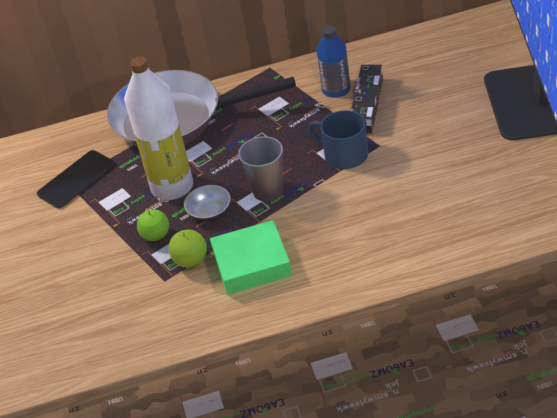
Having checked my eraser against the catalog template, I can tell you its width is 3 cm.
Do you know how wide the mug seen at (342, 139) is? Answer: I'd estimate 9 cm.
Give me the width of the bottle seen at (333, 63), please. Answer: 6 cm or so.
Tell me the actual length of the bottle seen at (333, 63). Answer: It measures roughly 16 cm.
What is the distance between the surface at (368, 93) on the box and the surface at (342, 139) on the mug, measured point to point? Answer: It comes to 19 cm.
